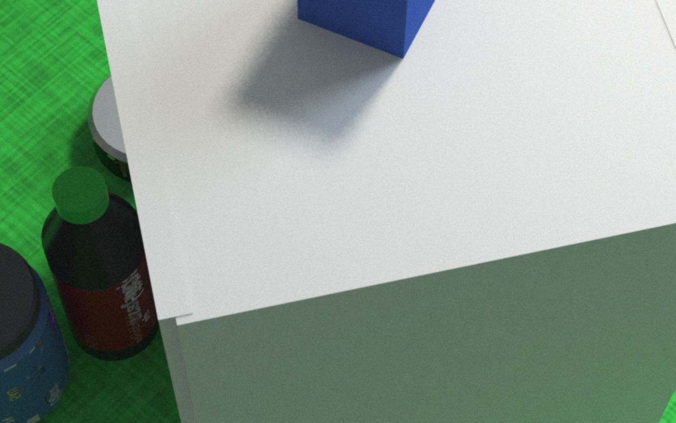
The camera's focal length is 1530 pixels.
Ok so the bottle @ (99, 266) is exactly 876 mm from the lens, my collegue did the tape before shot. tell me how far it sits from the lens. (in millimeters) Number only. 876
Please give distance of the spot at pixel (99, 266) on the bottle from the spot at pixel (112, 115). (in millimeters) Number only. 183
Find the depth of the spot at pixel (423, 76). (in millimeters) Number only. 636
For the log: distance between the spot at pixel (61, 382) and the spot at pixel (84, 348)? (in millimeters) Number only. 33
